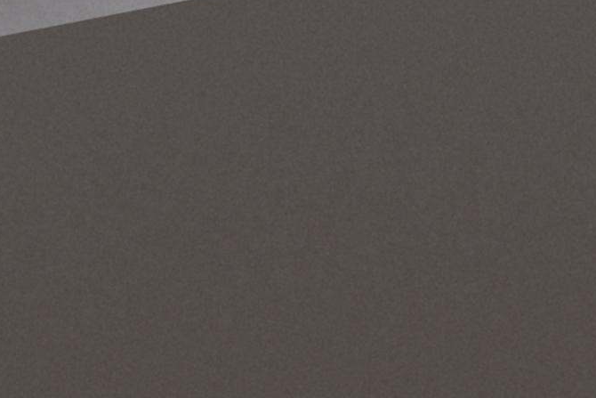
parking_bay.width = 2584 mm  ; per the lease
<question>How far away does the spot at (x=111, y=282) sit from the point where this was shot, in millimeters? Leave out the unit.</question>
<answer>271</answer>
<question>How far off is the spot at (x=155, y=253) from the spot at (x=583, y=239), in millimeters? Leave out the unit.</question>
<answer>53</answer>
